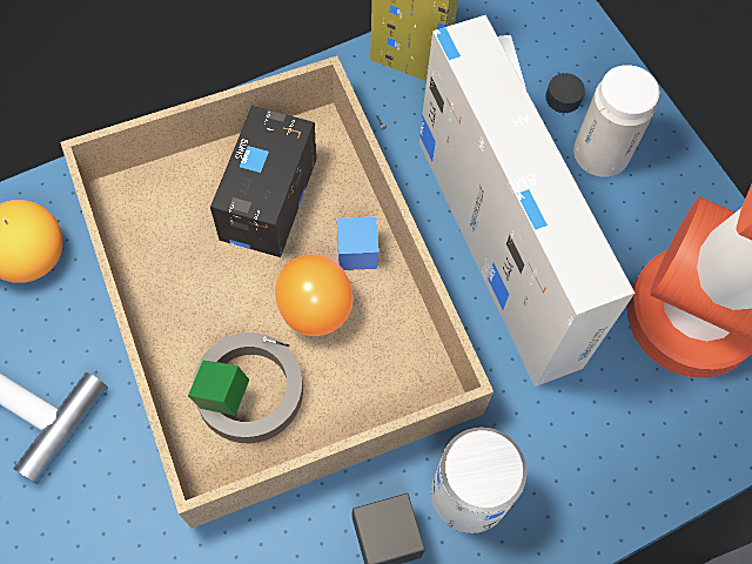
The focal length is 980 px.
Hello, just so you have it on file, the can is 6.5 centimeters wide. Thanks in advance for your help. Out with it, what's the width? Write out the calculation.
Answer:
Physical span ≈ 6.5 cm (from the question)
No estimate is needed, so the answer is 6.5 cm.
